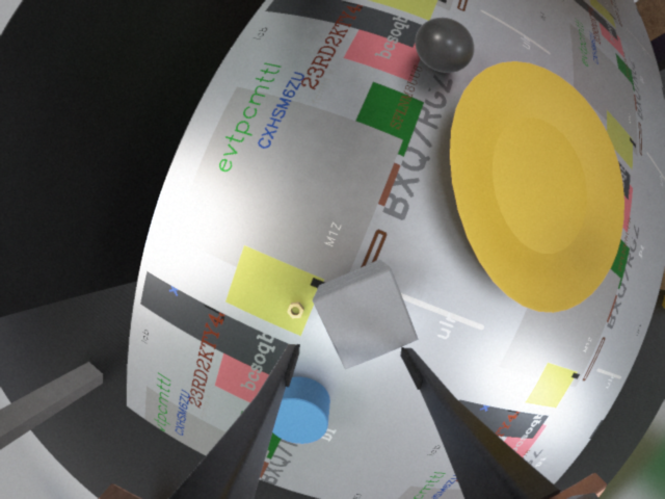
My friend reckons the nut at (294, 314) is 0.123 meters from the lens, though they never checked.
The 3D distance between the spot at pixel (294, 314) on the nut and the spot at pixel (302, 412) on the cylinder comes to 0.066 meters.
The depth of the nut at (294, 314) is 0.174 meters.
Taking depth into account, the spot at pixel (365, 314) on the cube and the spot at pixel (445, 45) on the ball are 0.171 meters apart.
